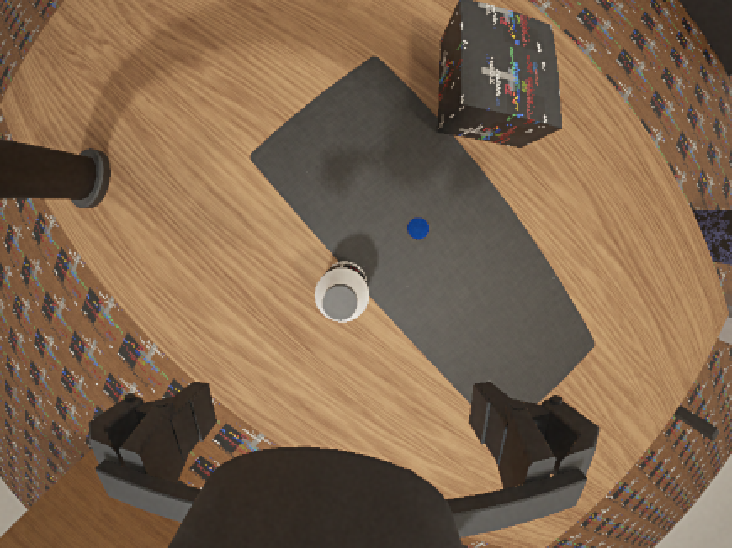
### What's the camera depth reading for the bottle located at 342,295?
10.5 in

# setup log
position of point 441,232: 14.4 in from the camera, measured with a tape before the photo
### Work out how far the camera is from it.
14.4 in

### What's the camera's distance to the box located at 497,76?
9.8 in

